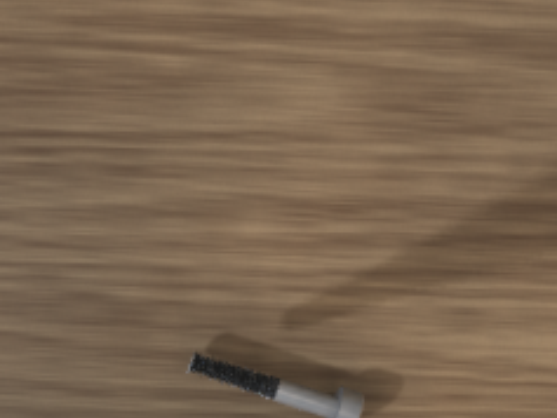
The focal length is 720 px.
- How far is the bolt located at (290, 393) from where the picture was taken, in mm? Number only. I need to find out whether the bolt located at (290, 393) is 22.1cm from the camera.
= 172
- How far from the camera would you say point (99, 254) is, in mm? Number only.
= 176
